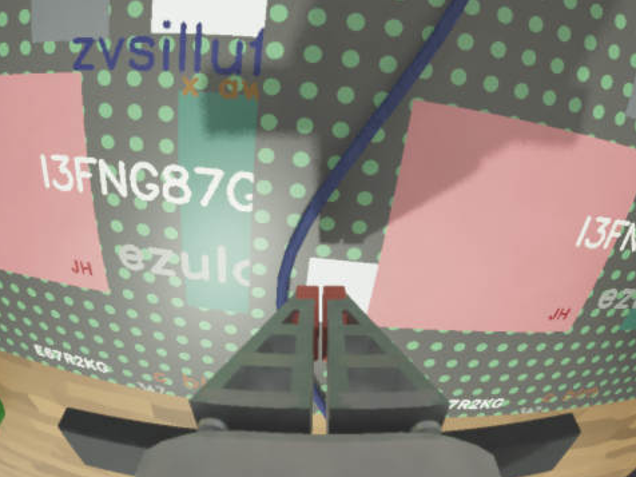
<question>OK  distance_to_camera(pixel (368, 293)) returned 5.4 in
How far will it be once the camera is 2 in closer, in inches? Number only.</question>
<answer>3.4</answer>
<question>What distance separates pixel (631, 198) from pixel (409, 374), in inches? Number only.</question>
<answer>4.3</answer>
